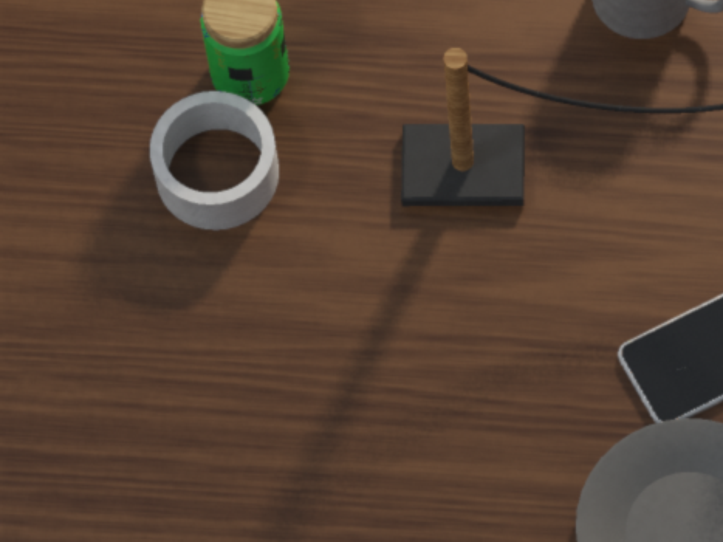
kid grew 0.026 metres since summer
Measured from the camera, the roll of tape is 3.28 metres away.
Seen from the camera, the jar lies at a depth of 3.2 metres.
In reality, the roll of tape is 0.09 metres wide.
